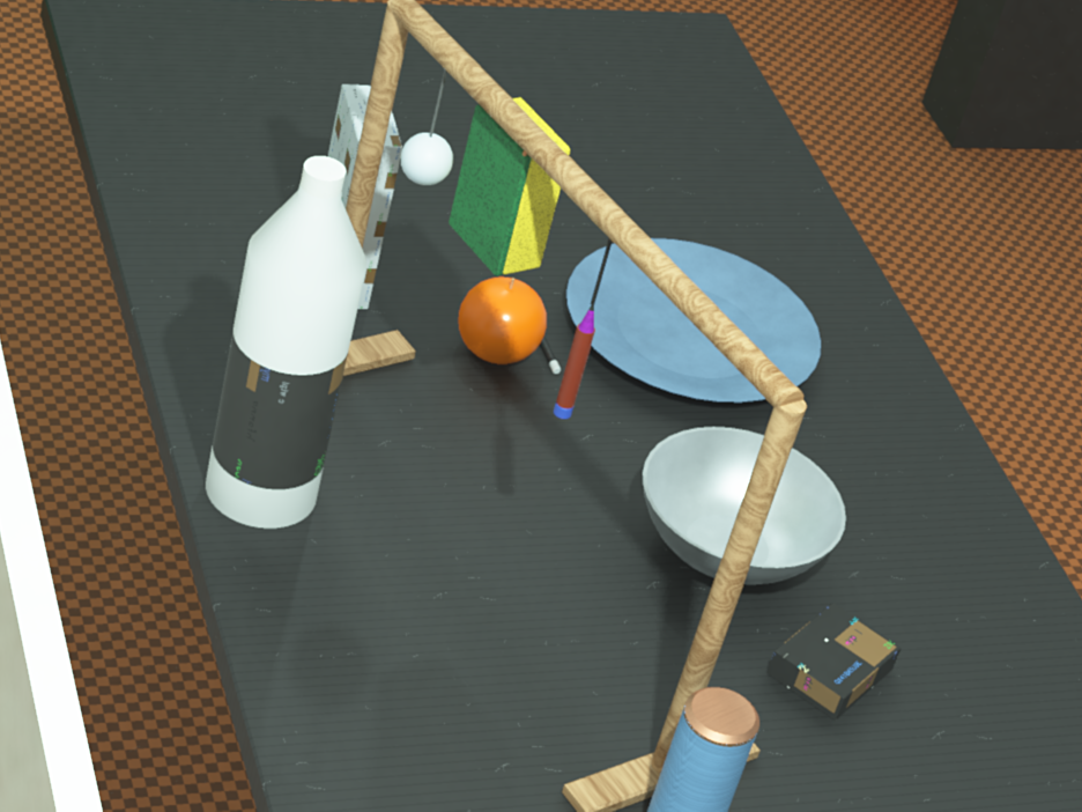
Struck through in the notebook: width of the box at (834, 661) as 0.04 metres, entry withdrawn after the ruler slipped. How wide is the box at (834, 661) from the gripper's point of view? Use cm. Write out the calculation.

Distance ≈ 206.6 cm
Edge pixels: (795, 633), (872, 687)
Apparent size = √((872 - 795)² + (687 - 633)²) = 94 px
Focal length ≈ 2680 px
True size = distance × apparent size / focal length = 206.6 × 94 / 2680 = 7.2 cm
